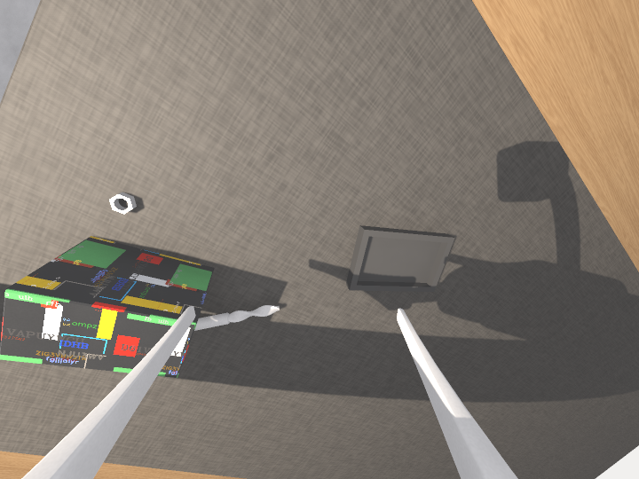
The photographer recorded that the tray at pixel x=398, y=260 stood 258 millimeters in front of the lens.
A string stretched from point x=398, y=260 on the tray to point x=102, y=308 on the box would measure 234 millimeters.
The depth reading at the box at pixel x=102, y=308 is 137 millimeters.
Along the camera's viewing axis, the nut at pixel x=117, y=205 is 181 millimeters out.
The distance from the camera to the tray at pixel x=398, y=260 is 258 millimeters.
